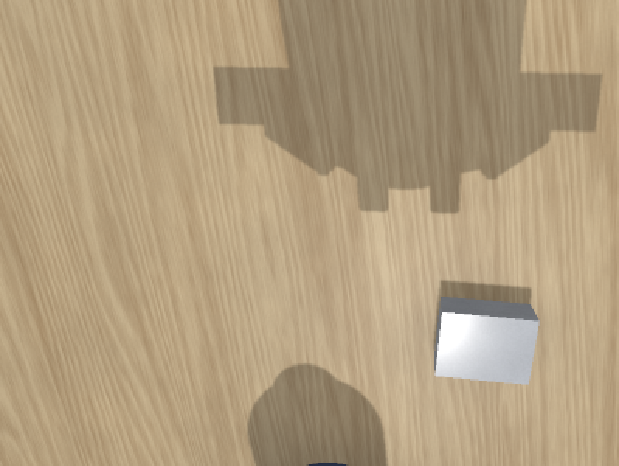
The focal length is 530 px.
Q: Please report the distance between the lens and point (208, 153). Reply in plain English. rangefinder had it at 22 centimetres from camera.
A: The camera depth at point (208, 153) is 22 centimetres.
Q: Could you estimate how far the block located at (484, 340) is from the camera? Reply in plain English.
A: The block located at (484, 340) is at a depth of 19.4 centimetres.
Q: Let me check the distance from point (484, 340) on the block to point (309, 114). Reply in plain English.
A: The segment joining point (484, 340) on the block and point (309, 114) has a length of 11 centimetres.
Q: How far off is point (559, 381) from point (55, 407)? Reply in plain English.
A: The segment joining point (55, 407) and point (559, 381) has a length of 23.1 centimetres.
